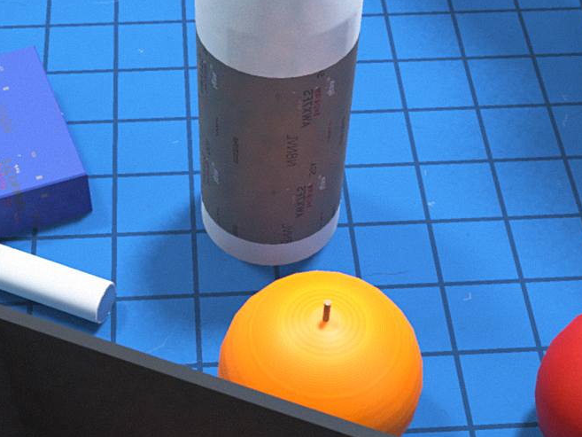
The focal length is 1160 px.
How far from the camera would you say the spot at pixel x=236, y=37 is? 0.419 metres
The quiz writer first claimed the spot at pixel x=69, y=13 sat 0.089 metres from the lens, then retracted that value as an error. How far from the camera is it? 0.619 metres
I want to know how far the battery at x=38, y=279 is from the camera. 0.485 metres
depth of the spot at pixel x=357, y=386 0.403 metres
